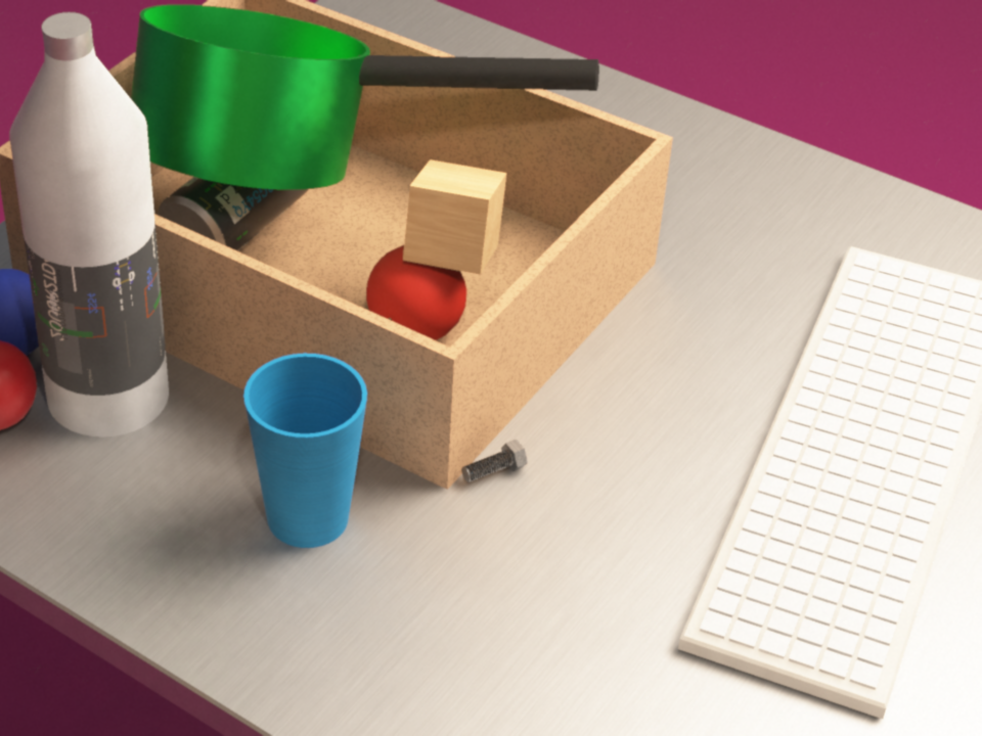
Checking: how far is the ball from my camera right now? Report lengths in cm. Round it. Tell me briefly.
I'd estimate 137 centimeters.

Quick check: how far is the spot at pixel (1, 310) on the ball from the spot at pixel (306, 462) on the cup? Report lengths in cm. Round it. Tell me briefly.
Approximately 29 centimeters.

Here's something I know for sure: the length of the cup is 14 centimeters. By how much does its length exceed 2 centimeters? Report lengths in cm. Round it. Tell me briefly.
Going by the figure you gave, it's 12 centimeters.

